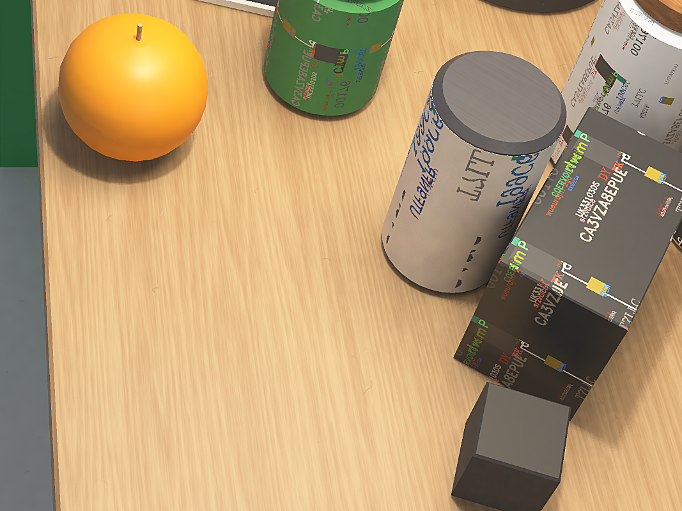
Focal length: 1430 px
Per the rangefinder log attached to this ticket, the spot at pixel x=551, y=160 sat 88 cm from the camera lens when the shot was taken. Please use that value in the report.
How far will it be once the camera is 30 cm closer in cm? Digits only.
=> 58
